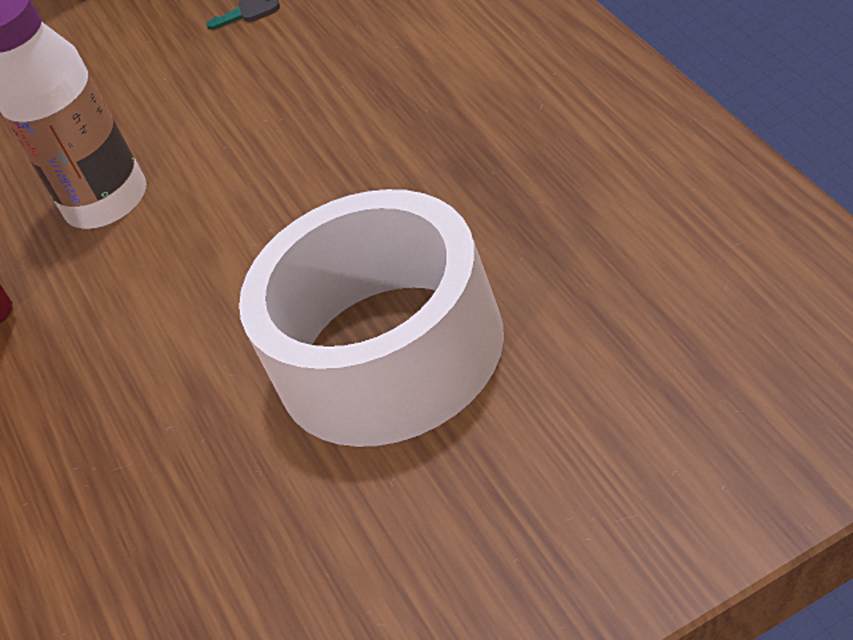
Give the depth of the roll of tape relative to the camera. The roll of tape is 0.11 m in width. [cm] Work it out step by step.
Physical span ≈ 11.0 cm, as given
Edges: (267, 372), (481, 265)
Apparent span = √((481 − 267)² + (372 − 265)²) = 239 px
Focal length ≈ 1640 px
Distance from the camera = focal length × physical span / apparent span = 1640 × 11.0 / 239 = 75.5 cm
